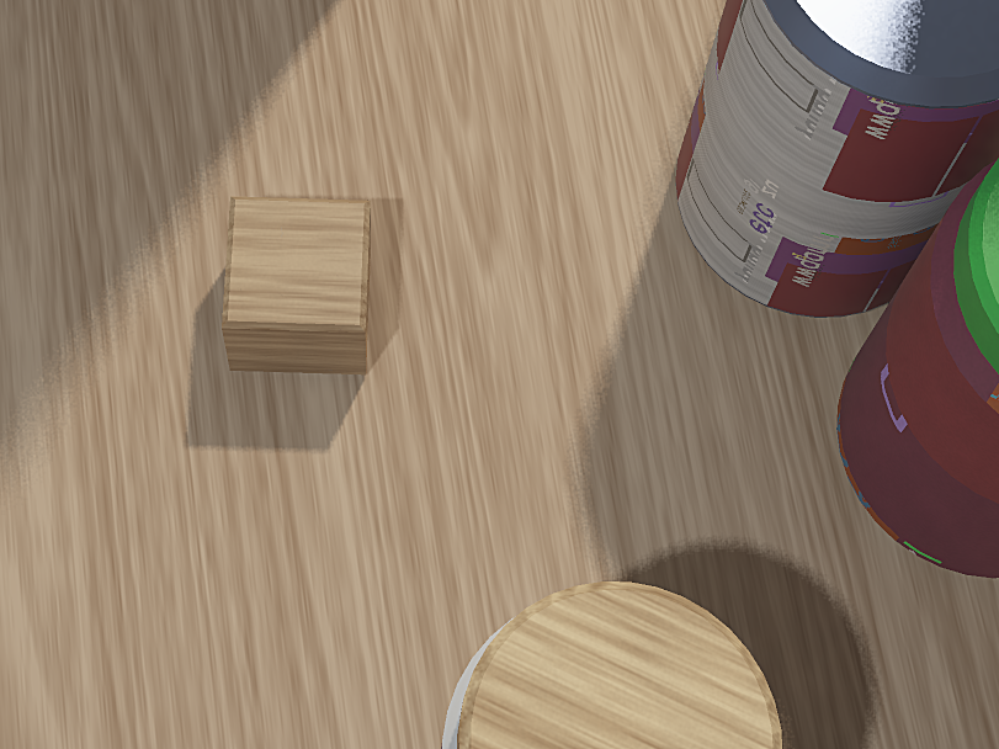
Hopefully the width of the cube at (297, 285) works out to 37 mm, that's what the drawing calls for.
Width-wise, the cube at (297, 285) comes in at 32 mm.
